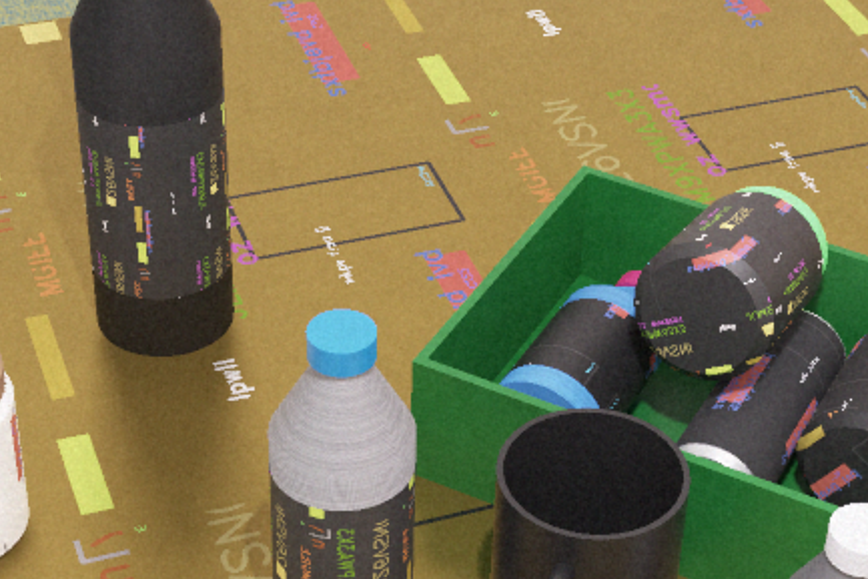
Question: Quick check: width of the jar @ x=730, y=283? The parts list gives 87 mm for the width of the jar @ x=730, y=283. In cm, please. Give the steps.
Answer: Physical size ~ 8.7 cm (given)
Answer: 8.7 cm
